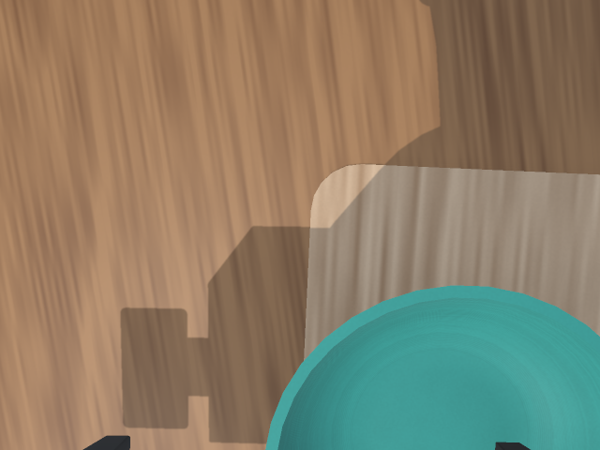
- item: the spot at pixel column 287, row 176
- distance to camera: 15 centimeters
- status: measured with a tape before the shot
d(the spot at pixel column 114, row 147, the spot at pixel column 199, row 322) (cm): 5.6
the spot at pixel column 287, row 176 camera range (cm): 15
